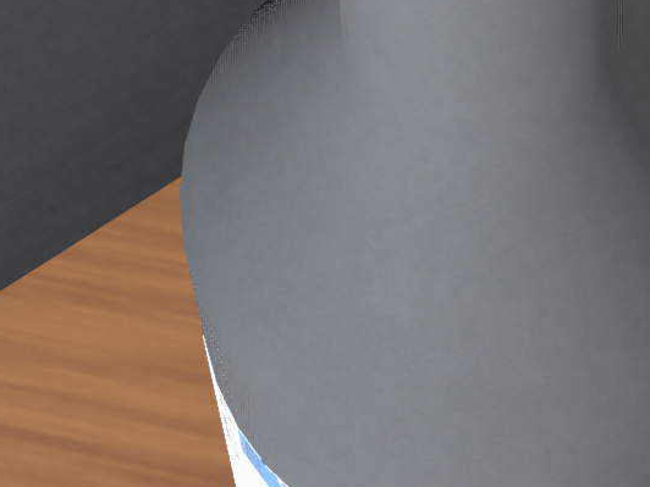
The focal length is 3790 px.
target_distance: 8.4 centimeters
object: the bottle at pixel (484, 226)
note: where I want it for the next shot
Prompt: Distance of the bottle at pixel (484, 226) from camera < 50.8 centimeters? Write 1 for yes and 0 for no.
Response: 1

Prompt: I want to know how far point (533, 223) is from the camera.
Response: Roughly 42.8 centimeters.

